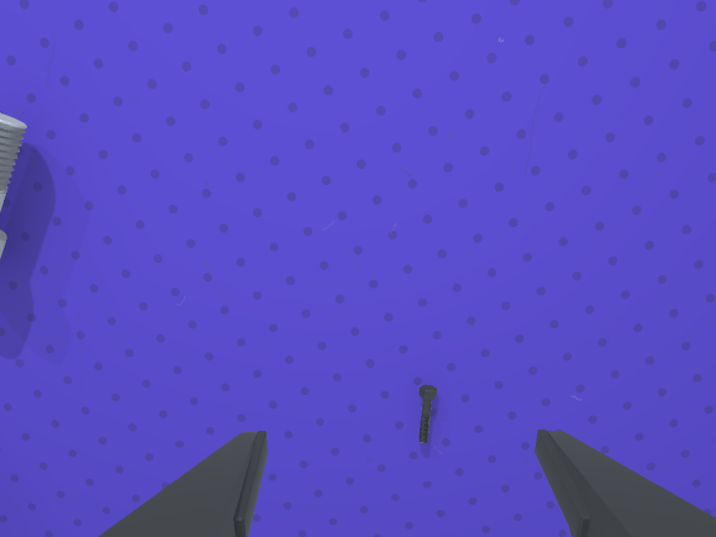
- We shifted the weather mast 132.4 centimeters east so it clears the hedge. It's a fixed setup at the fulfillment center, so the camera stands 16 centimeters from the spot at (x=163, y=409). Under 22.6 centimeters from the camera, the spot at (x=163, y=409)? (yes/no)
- yes
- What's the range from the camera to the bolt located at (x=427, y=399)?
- 15.3 centimeters
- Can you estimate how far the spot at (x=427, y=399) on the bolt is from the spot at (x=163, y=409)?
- 8 centimeters
